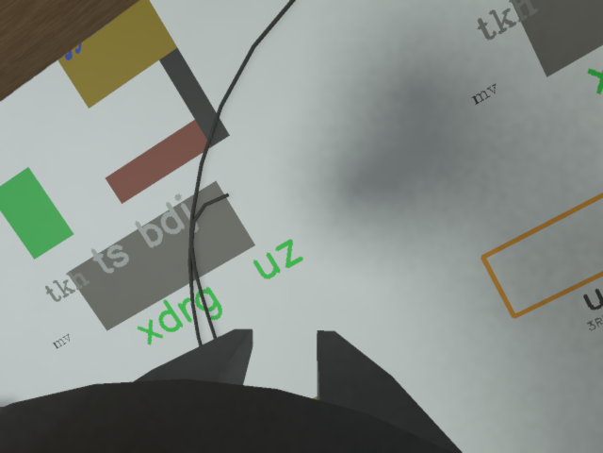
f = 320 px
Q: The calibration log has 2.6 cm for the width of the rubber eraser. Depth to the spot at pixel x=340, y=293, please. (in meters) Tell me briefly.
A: Maybe 0.263 meters.
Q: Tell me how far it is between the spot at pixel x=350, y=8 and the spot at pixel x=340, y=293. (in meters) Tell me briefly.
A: Roughly 0.212 meters.
